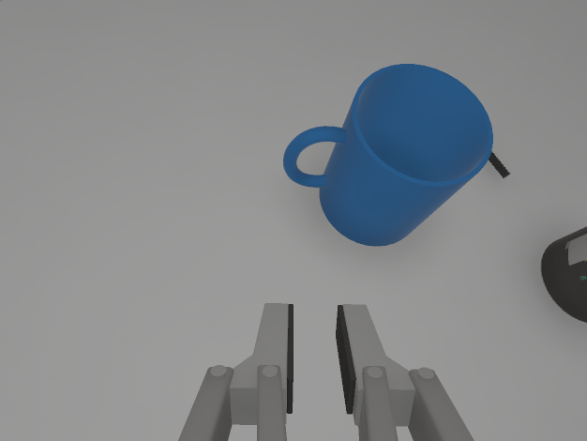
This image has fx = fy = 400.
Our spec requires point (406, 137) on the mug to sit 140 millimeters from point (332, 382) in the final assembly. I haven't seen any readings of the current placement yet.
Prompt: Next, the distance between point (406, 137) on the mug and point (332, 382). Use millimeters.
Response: about 199 millimeters

